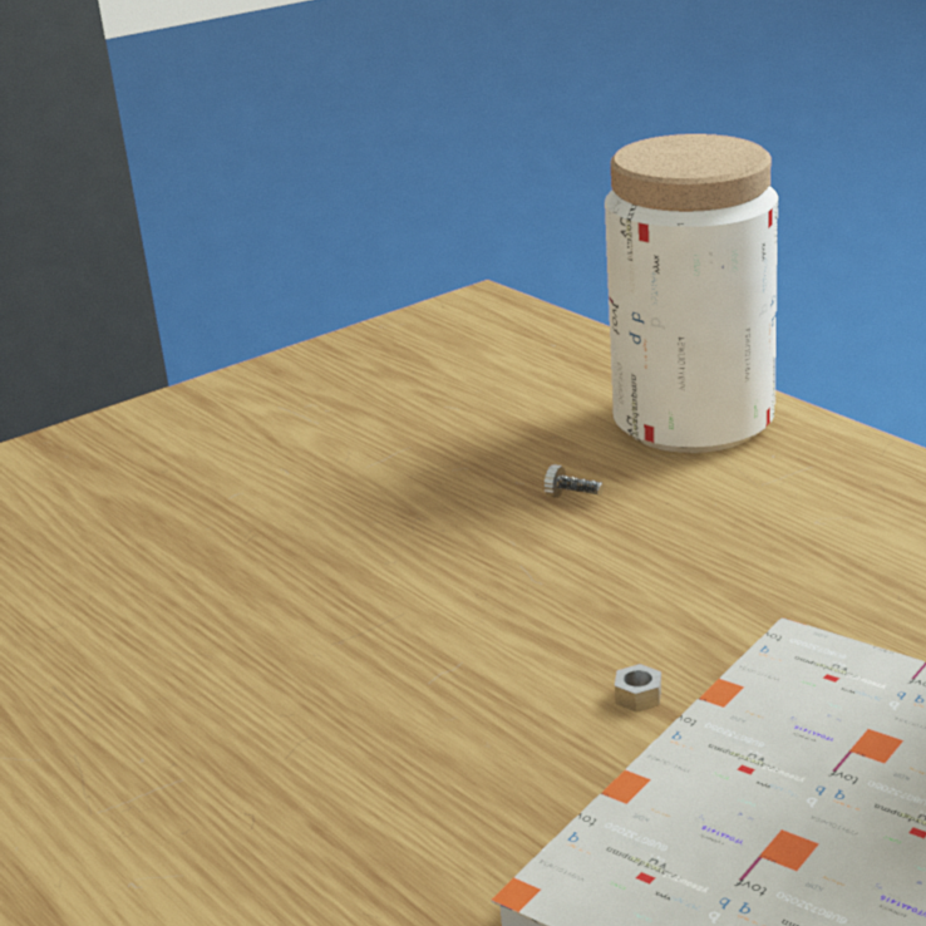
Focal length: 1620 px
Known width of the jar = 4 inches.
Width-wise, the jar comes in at 4 inches.
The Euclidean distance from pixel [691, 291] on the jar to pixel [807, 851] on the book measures 16 inches.
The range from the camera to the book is 26 inches.
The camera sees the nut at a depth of 31 inches.
